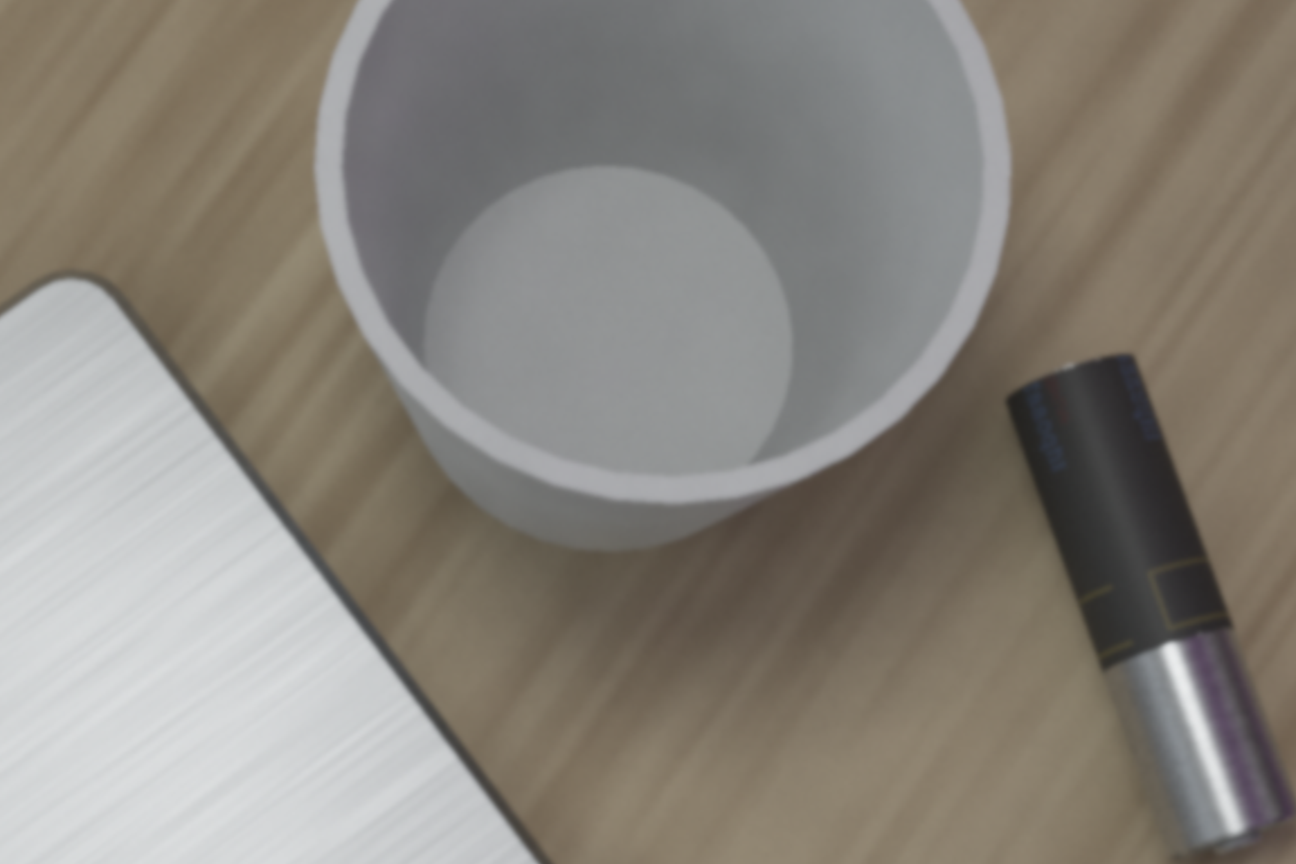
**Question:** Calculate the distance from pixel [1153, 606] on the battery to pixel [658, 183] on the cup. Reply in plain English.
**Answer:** The distance is about 8.8 cm.

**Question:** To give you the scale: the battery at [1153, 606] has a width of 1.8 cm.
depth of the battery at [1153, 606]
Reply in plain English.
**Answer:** 53.9 cm.

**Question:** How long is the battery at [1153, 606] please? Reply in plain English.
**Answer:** It's 6.7 cm long.

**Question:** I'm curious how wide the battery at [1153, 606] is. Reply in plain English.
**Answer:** 1.8 cm wide.

